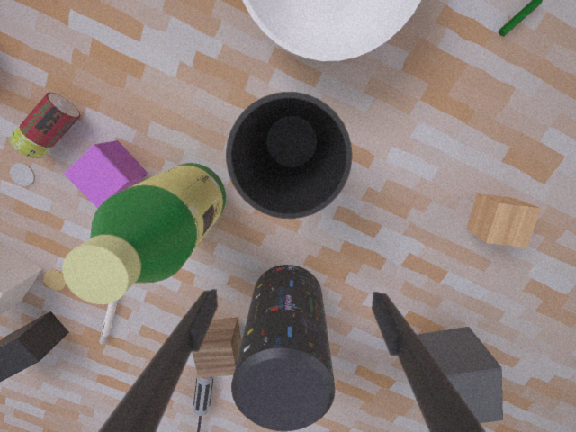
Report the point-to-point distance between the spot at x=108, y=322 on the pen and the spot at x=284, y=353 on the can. roughly 8.7 inches
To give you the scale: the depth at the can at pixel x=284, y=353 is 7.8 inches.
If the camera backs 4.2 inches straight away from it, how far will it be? 12 inches
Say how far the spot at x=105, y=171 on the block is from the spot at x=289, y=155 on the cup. roughly 5.6 inches
